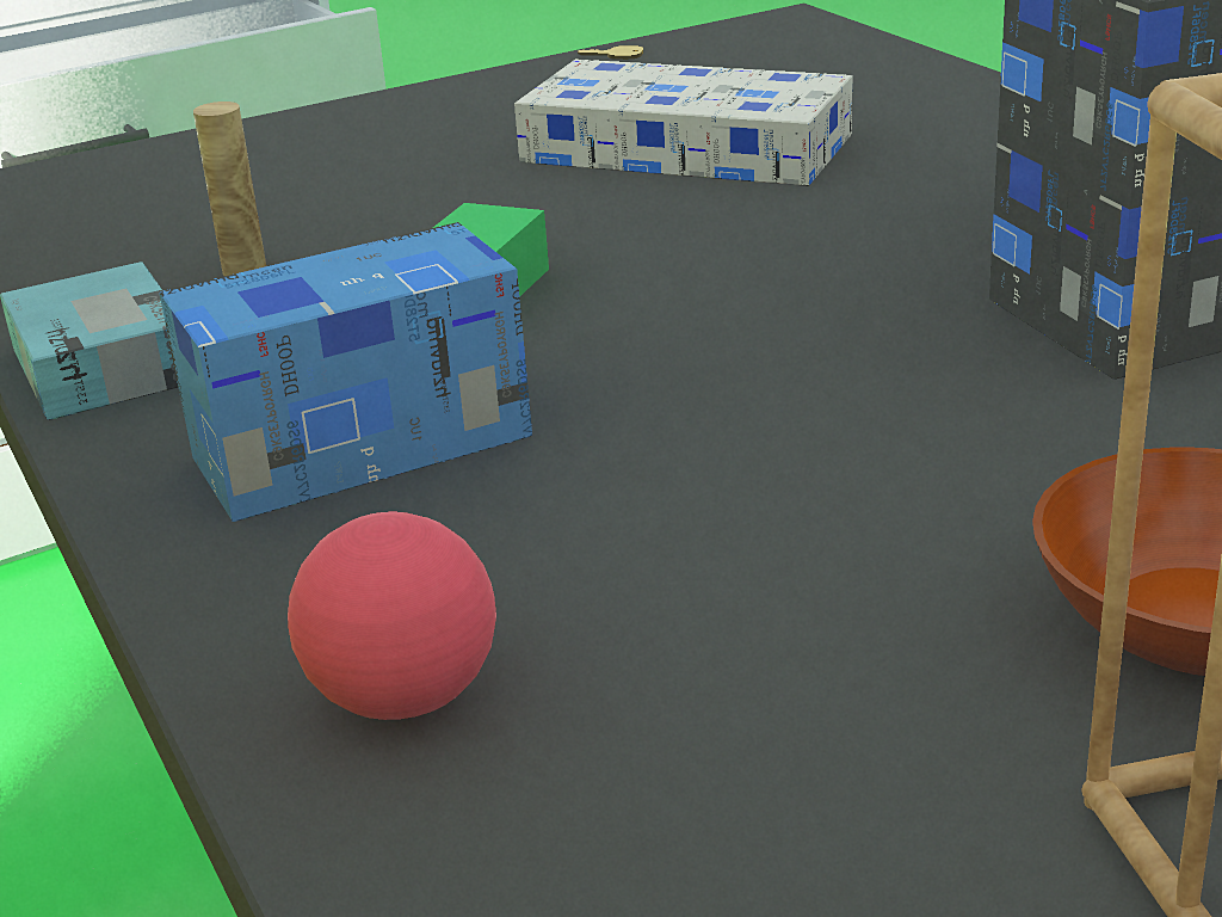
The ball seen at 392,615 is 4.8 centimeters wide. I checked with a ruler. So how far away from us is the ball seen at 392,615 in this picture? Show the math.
Real size = 4.8 cm (from the question)
Endpoints: (319, 542), (465, 688)
Size in pixels = √((465 - 319)² + (688 - 542)²) = 206 px
Focal length ≈ 1710 px
Distance = focal length × real size / size in pixels = 1710 × 4.8 / 206 = 39.8 cm
